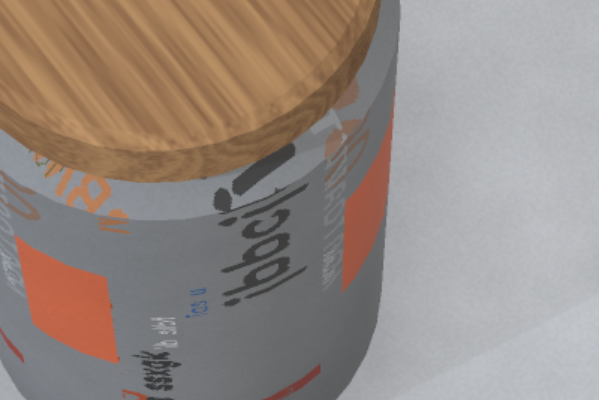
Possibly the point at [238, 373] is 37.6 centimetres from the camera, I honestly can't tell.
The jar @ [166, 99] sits 44.3 centimetres from the camera.
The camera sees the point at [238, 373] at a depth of 51.9 centimetres.
